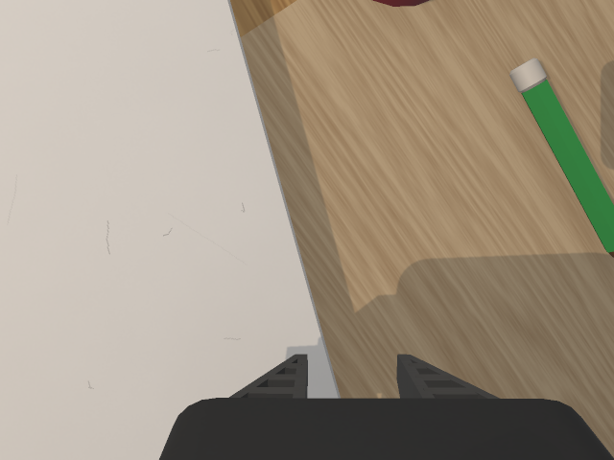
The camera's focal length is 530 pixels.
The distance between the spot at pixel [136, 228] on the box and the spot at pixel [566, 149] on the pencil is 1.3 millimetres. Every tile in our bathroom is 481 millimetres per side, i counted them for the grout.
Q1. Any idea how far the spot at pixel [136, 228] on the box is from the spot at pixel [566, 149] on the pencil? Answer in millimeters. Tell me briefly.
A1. Roughly 146 millimetres. The 1.3 millimetres figure must have the wrong number or unit.

